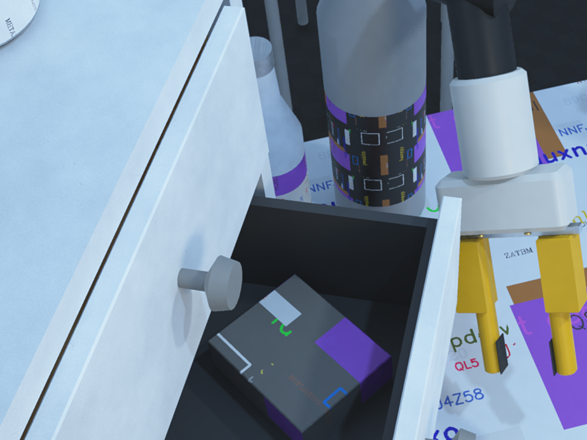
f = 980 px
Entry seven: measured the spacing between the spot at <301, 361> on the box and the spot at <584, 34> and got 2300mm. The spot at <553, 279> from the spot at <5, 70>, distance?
~433mm.
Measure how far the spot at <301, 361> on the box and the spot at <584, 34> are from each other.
2300mm.
